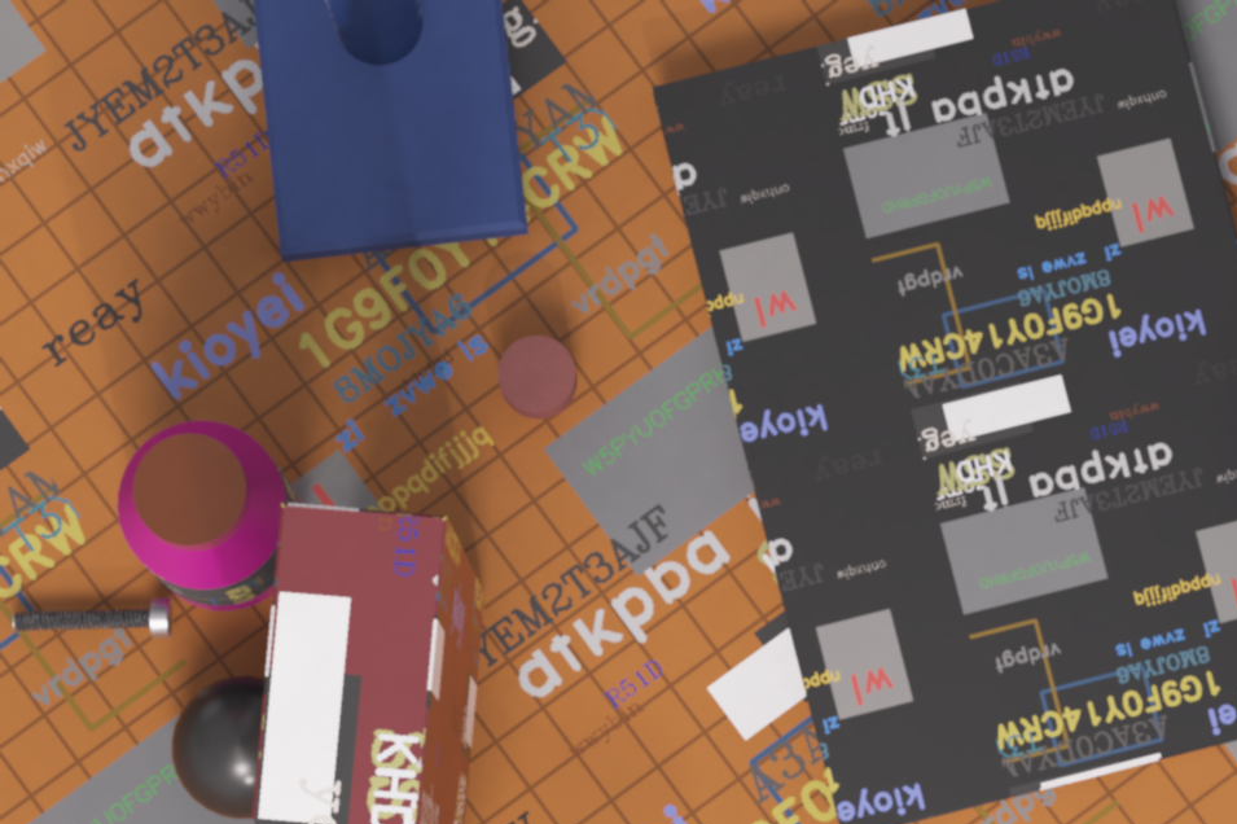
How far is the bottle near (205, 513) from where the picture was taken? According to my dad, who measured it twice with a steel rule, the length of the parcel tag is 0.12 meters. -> 1.51 meters
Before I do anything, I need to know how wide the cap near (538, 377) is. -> 0.02 meters
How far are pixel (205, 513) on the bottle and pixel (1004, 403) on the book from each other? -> 0.24 meters
